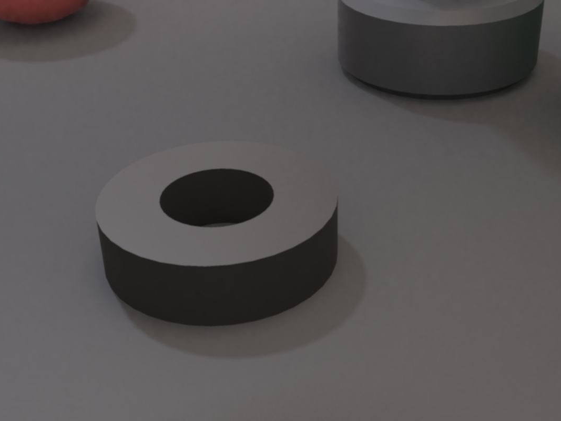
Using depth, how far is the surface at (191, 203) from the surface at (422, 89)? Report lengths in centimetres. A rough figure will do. 12 cm.
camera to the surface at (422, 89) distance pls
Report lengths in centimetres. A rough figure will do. 34 cm.
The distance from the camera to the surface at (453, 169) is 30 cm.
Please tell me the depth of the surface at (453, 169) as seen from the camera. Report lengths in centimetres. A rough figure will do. 30 cm.
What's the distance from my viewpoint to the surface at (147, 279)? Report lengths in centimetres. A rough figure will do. 23 cm.
